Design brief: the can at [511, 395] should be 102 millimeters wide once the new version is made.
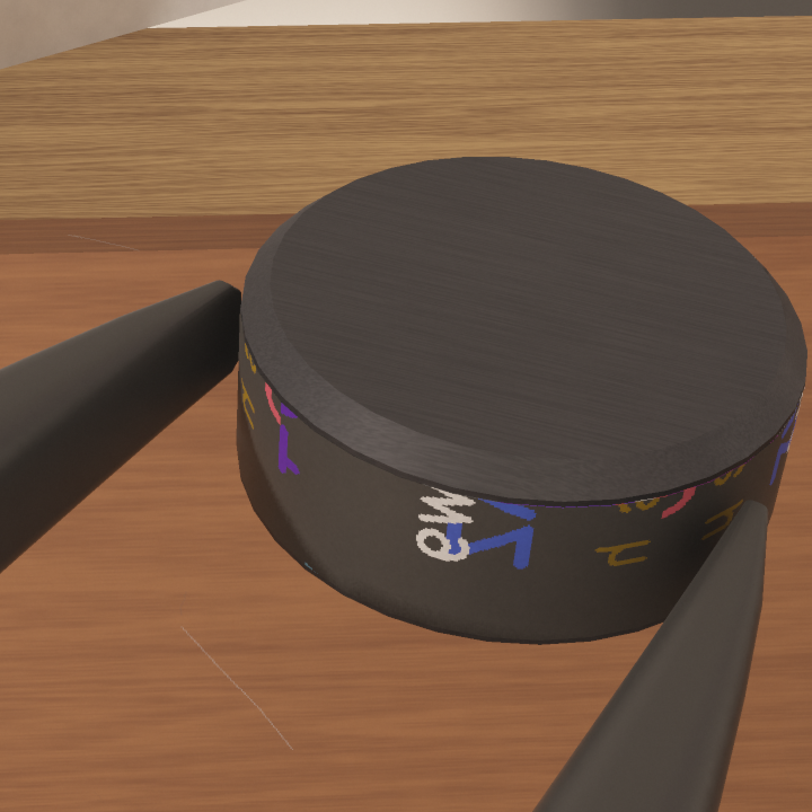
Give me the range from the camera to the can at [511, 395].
270 millimeters

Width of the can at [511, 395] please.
81 millimeters

